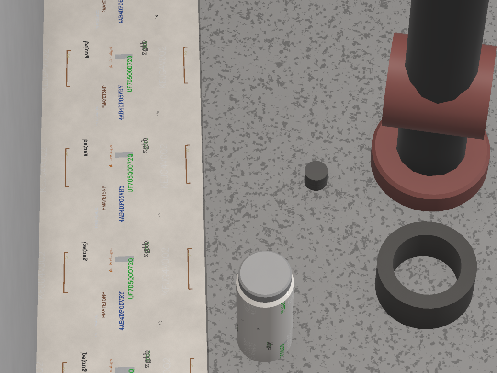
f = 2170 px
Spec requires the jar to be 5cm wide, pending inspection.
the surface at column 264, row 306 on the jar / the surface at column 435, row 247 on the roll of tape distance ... 26cm
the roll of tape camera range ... 244cm
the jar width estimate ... 6cm
